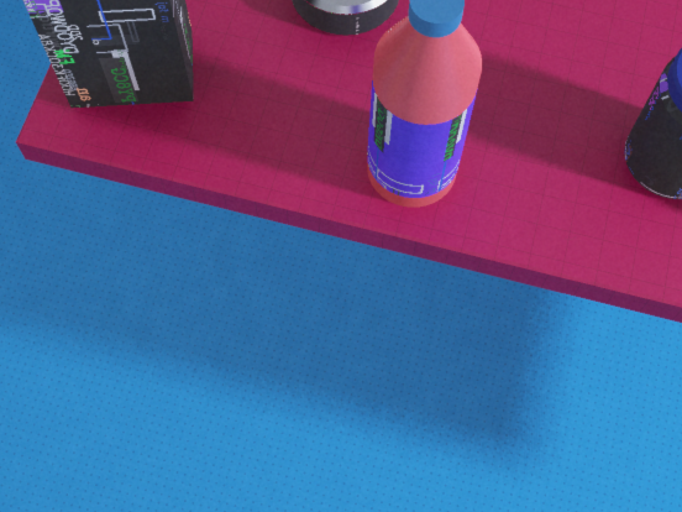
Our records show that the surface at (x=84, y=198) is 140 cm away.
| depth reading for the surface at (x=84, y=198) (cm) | 140 |
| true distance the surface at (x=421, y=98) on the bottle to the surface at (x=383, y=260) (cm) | 80 |
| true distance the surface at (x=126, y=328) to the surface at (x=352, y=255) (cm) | 31 |
